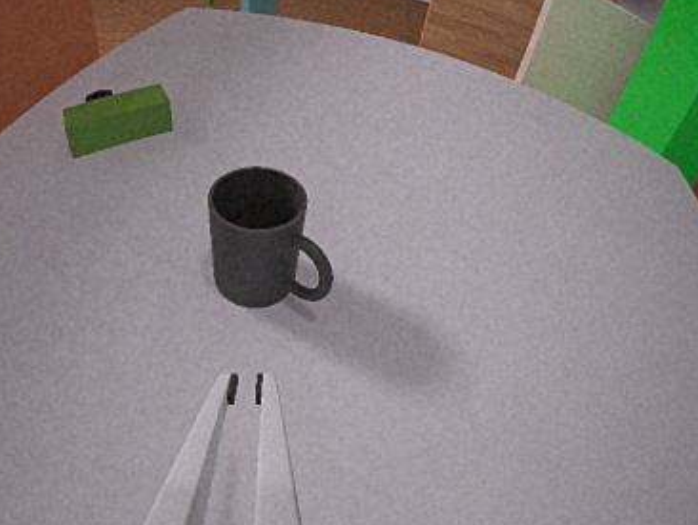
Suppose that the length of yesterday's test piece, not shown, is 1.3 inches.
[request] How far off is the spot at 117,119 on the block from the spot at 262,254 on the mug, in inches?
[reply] 11.3 inches
